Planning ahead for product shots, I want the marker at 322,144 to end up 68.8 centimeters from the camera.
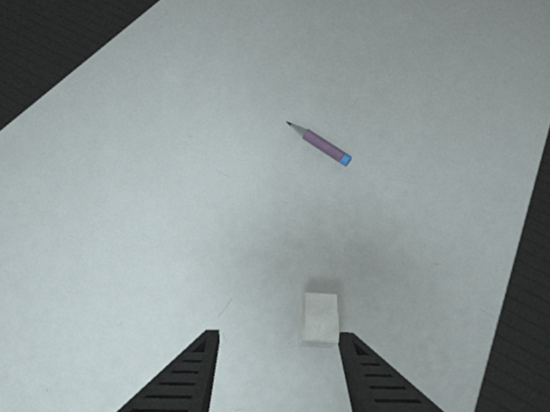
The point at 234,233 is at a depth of 37.6 centimeters.
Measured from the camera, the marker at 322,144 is 42.3 centimeters away.
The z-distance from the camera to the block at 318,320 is 30.5 centimeters.
